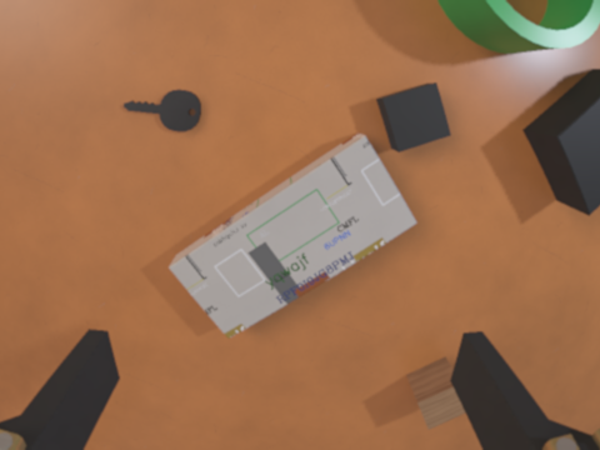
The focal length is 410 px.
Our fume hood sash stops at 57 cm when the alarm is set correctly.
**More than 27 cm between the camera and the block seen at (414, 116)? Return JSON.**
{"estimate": false}

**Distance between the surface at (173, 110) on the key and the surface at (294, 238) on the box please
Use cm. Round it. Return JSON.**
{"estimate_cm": 10}

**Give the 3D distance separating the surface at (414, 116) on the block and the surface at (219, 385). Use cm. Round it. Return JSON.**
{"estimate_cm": 22}

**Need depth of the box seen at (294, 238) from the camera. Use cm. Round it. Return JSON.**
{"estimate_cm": 22}

